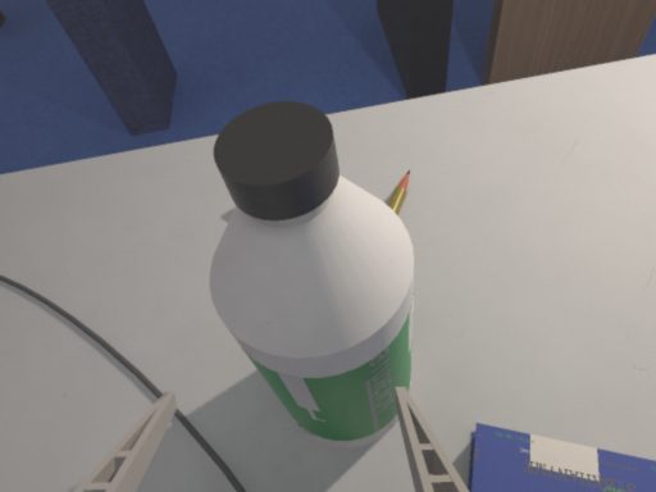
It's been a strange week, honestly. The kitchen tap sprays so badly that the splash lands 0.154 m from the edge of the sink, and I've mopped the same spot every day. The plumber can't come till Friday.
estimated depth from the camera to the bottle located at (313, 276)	0.124 m
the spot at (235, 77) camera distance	1.752 m
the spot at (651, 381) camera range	0.231 m
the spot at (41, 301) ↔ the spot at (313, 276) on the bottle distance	0.269 m
